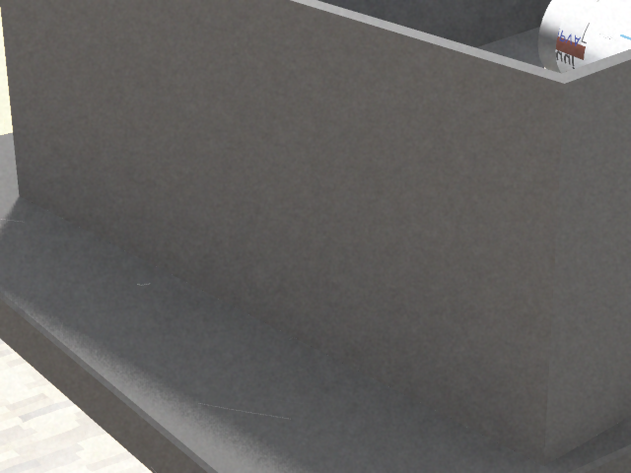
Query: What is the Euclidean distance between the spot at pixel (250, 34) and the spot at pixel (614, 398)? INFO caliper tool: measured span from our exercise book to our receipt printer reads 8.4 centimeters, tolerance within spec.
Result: 23.1 centimeters.
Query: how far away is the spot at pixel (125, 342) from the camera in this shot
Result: 77.9 centimeters.
